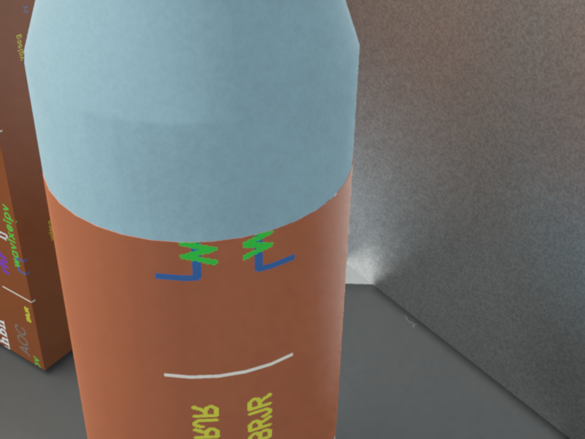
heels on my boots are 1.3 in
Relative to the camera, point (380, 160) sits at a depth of 11.6 in.
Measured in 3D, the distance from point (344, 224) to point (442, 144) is 4 in.
